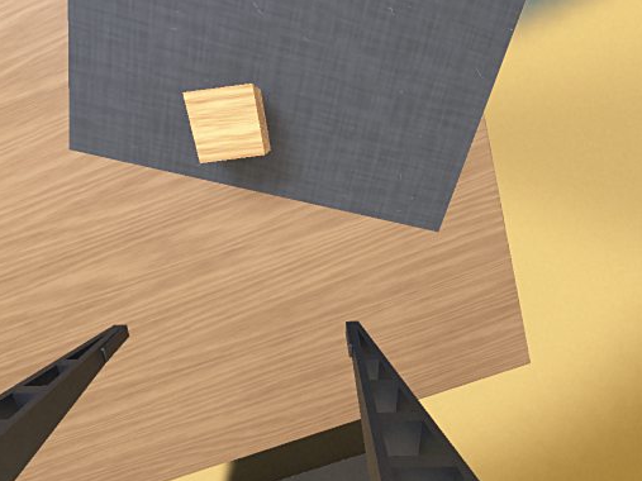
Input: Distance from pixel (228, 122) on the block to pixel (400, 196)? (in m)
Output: 0.147
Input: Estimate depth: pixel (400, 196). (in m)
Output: 0.275
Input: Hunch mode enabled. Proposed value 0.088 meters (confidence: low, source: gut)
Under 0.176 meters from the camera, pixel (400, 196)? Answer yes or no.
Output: No.
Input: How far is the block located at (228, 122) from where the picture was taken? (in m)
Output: 0.208
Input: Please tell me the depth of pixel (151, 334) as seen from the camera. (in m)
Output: 0.308
